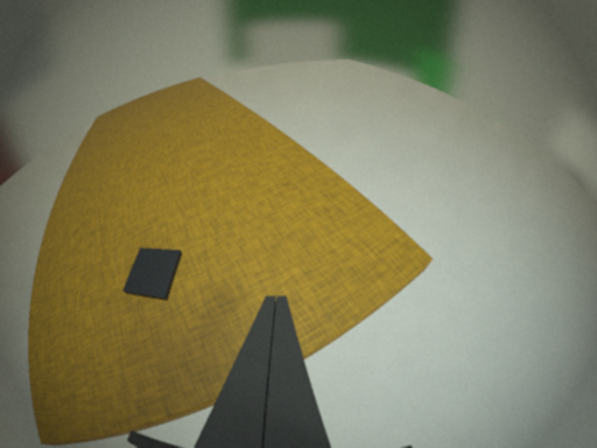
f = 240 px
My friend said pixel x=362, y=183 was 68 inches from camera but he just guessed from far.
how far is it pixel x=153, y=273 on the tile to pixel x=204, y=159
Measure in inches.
9.1 inches.
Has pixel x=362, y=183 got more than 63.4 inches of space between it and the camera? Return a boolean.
False
